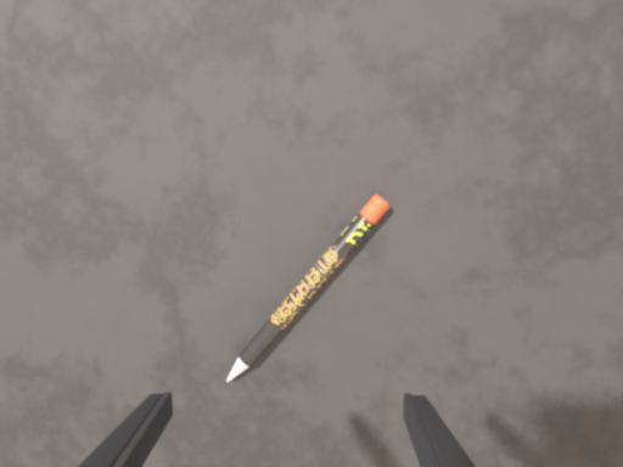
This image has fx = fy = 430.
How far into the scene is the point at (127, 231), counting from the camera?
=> 263 millimeters
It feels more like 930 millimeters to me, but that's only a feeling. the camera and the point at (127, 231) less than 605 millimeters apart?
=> yes
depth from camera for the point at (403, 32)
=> 235 millimeters
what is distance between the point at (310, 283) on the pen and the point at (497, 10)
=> 179 millimeters
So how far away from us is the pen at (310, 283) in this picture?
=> 247 millimeters
